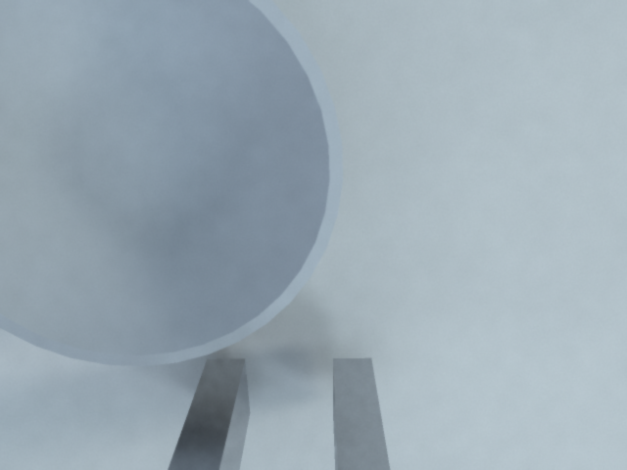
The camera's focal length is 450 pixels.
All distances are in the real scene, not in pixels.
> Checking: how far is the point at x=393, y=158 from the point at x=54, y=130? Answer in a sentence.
As the crow flies, the point at x=393, y=158 to the point at x=54, y=130 is 0.089 m.
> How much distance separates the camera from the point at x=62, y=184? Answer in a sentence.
The range from the camera to the point at x=62, y=184 is 0.118 m.
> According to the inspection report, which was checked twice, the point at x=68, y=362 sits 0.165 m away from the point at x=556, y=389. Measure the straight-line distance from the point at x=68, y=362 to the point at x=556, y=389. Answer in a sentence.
Measured point to point, the point at x=68, y=362 and the point at x=556, y=389 are 0.165 m apart.
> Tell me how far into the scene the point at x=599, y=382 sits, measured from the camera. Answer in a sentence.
The camera is separated from the point at x=599, y=382 by 0.165 m.
